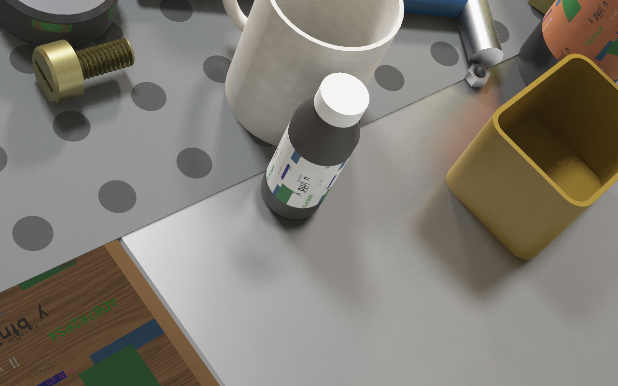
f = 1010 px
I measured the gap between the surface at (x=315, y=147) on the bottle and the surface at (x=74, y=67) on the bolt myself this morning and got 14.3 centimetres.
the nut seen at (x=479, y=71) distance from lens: 67.9 centimetres
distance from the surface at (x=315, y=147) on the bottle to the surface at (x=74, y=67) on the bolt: 14.3 centimetres
